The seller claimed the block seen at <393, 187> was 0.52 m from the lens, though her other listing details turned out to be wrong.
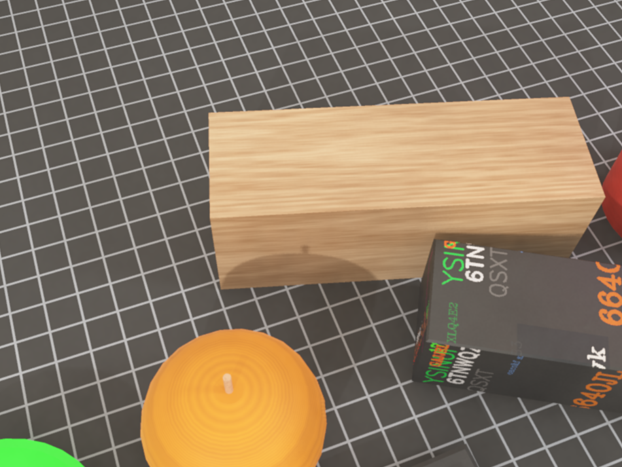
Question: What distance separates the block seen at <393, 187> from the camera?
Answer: 0.286 m.

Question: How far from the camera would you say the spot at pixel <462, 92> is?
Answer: 0.388 m.

